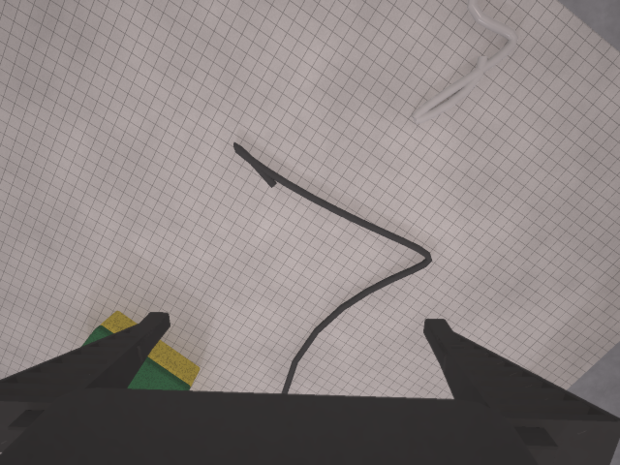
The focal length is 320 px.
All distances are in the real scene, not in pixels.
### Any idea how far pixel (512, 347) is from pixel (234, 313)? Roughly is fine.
roughly 23 cm

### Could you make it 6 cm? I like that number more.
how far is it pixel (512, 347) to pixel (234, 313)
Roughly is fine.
roughly 23 cm

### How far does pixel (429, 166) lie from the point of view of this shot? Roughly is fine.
roughly 23 cm

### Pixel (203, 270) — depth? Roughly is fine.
roughly 26 cm

